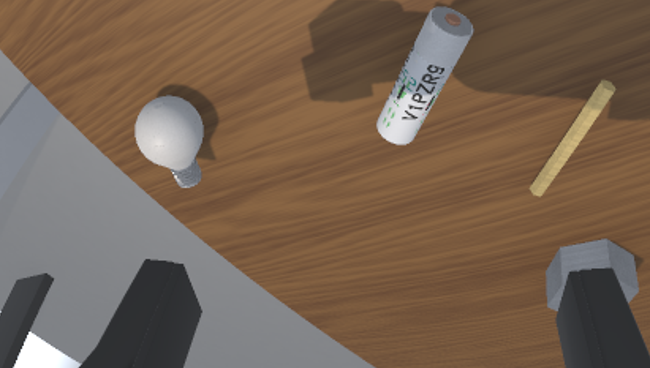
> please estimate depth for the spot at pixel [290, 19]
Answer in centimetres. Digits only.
17.4
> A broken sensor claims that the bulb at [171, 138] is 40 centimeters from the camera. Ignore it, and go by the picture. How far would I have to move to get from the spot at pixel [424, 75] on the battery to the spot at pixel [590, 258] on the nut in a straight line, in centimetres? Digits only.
12.8
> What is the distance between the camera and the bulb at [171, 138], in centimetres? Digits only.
19.8
